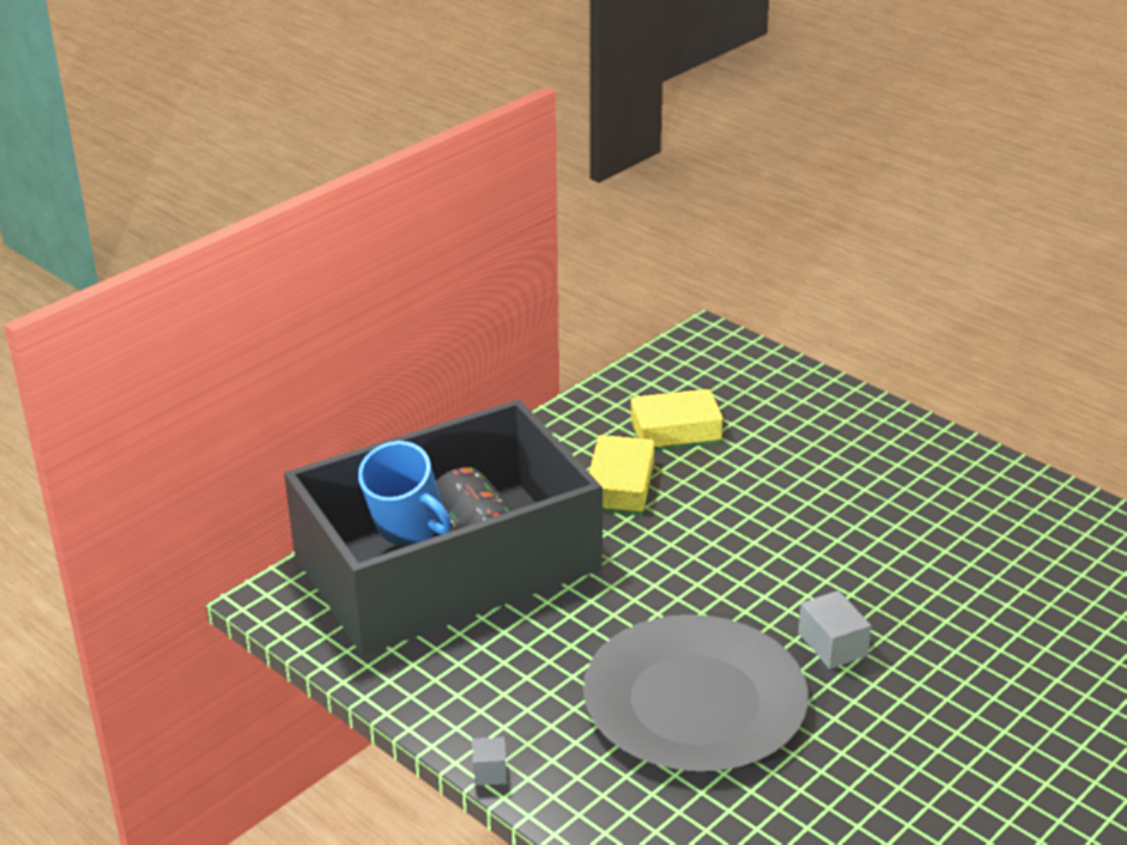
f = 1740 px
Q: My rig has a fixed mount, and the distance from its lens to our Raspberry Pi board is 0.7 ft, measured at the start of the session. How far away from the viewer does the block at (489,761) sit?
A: 5.6 ft
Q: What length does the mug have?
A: 0.4 ft
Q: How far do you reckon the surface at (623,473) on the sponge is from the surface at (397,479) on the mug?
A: 0.9 ft
